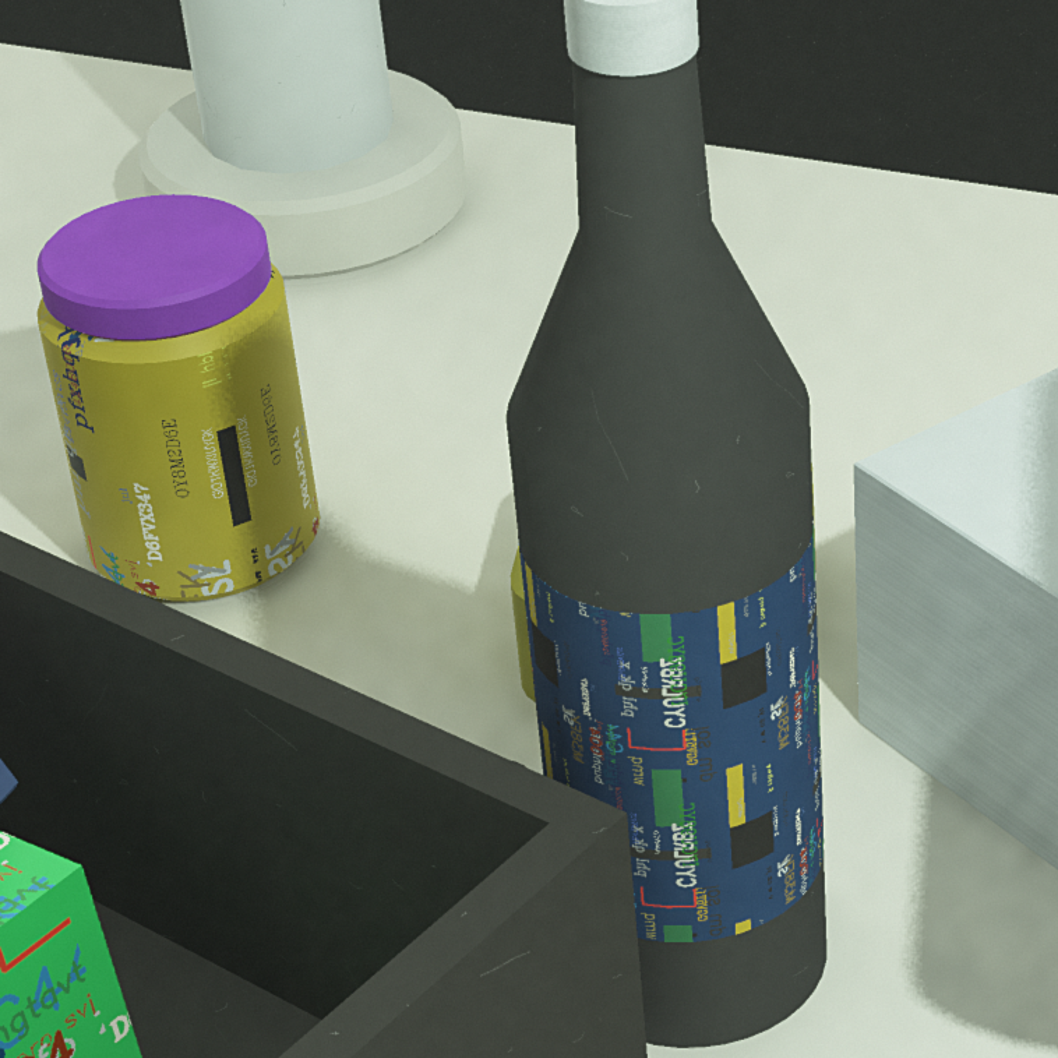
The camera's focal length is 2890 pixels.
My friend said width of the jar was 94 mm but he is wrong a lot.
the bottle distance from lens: 702 mm.
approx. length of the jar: 135 mm.
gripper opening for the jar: 78 mm.
